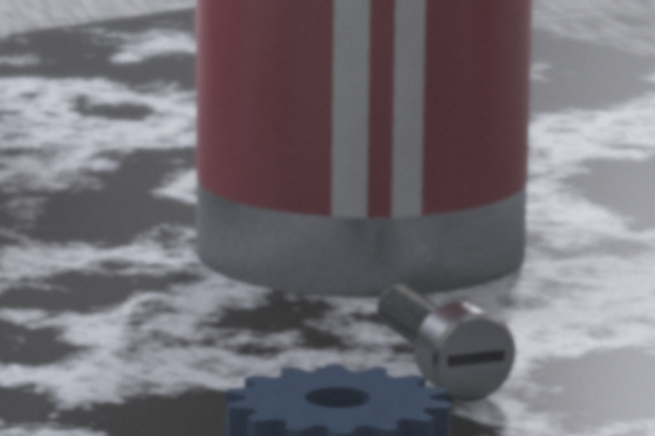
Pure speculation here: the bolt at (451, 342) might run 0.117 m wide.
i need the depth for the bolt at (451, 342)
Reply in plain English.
The z-distance from the camera to the bolt at (451, 342) is 0.581 m.
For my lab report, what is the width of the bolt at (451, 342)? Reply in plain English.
The true width of the bolt at (451, 342) is 0.014 m.
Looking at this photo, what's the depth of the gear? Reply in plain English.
The depth of the gear is 0.532 m.
